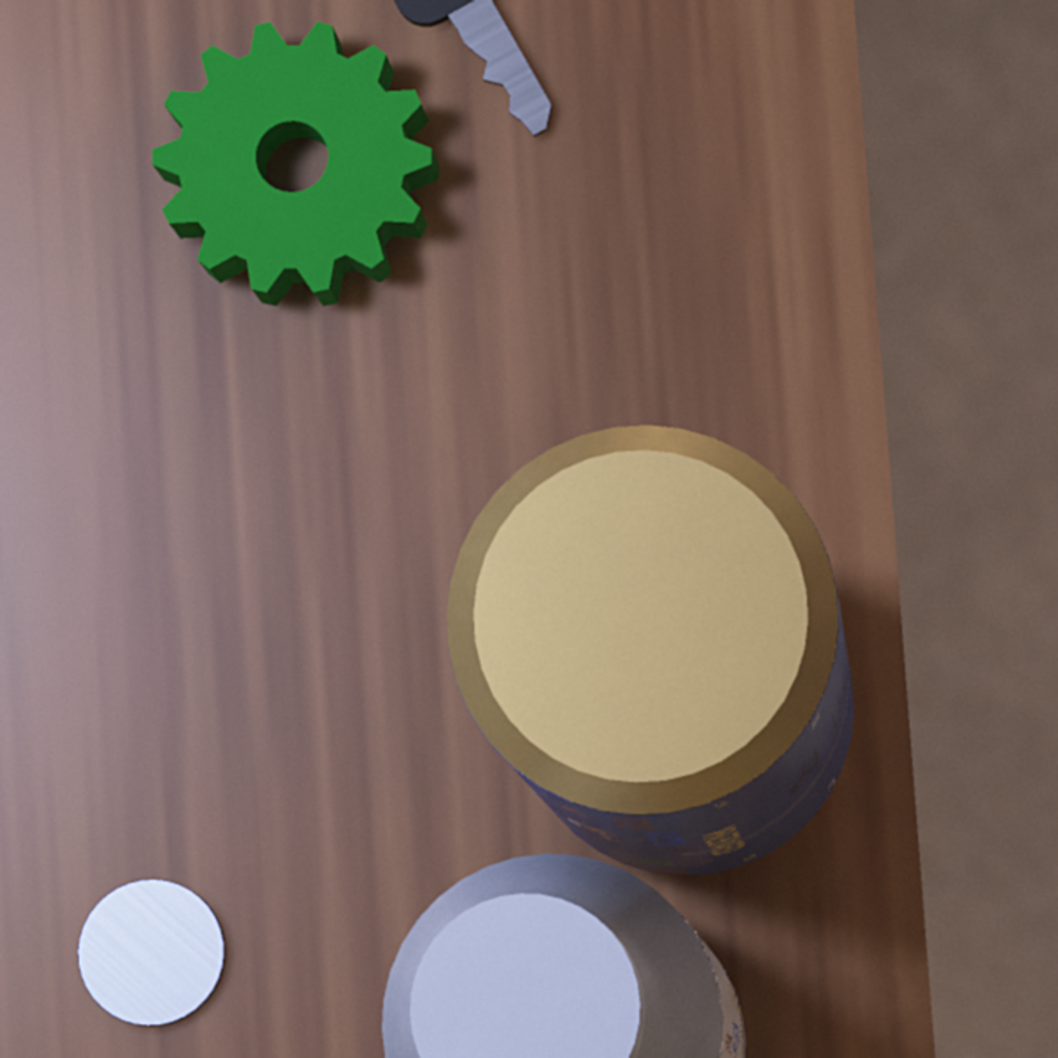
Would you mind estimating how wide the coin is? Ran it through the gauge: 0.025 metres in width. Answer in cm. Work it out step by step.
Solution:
True size ~ 2.5 cm (from the question)
So the width is 2.5 cm.
